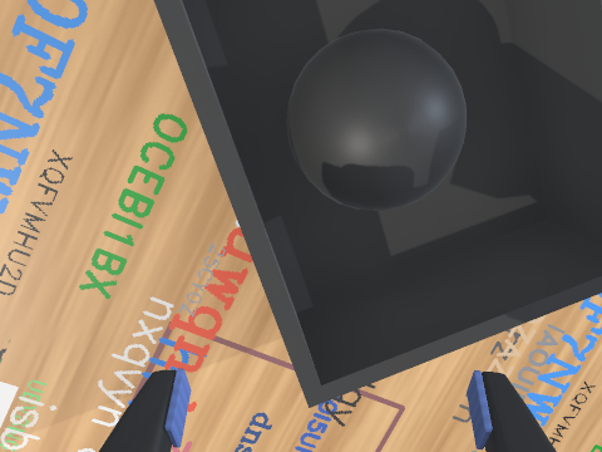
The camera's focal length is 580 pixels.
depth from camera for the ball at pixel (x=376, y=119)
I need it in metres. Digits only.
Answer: 0.185
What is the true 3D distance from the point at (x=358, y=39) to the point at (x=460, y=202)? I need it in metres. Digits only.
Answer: 0.104
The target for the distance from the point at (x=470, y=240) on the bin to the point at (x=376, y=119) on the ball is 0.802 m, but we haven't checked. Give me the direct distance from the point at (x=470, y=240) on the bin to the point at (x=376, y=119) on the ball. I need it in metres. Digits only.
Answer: 0.114
